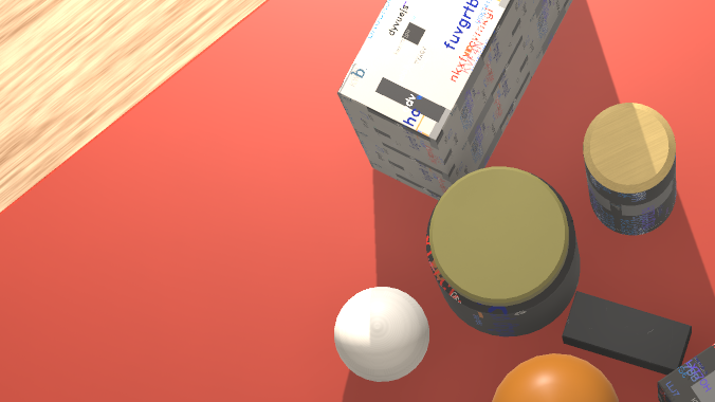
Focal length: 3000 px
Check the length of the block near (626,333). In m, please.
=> 0.07 metres
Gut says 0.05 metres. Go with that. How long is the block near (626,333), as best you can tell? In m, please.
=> 0.07 metres
